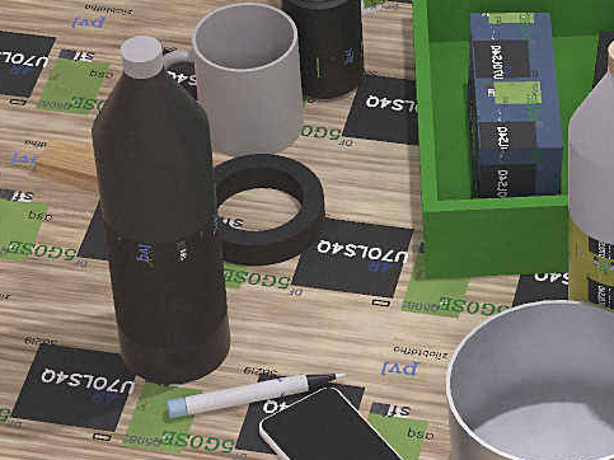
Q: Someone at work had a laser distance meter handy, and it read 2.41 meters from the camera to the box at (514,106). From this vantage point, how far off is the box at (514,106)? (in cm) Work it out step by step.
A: Depth ~ 241.0 cm, as given
There's nothing to calculate: the depth is 241.0 cm.
